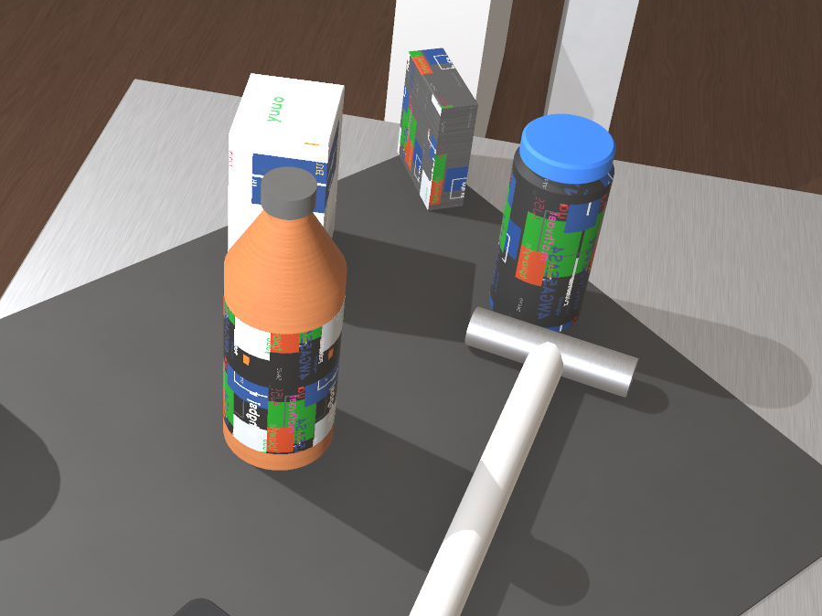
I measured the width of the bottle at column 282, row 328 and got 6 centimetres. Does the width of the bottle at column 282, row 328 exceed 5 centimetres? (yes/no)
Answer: Yes
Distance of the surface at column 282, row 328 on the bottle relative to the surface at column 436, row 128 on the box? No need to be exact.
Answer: 26 centimetres
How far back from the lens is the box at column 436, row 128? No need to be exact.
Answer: The camera is 86 centimetres from the box at column 436, row 128.
